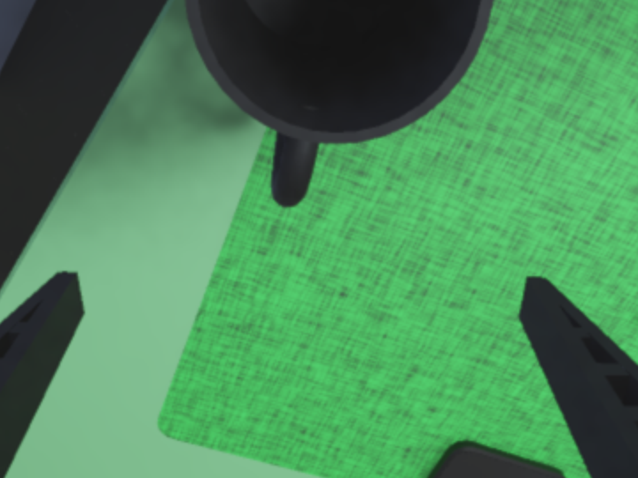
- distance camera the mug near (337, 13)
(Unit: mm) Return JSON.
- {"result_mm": 253}
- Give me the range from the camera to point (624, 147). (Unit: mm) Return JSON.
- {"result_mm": 288}
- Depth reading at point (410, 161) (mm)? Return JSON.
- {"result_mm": 287}
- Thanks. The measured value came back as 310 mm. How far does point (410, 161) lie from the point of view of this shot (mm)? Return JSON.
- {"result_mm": 310}
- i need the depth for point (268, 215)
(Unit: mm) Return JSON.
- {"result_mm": 320}
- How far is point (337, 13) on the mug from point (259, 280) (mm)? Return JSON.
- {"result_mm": 137}
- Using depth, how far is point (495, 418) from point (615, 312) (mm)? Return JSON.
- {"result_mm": 92}
